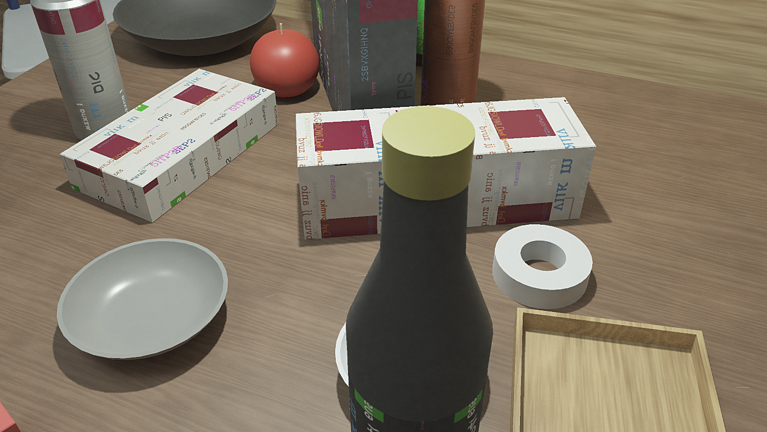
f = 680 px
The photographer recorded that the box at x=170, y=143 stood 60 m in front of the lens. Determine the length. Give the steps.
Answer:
60 m can't be right, so I'll go by the picture.
Distance ≈ 59.7 cm
Edge pixels: (91, 196), (267, 89)
Apparent size = √((267 − 91)² + (196 − 89)²) = 206 px
Physical size = distance × apparent size ÷ focal length = 59.7 × 206 ÷ 680 = 18.1 cm
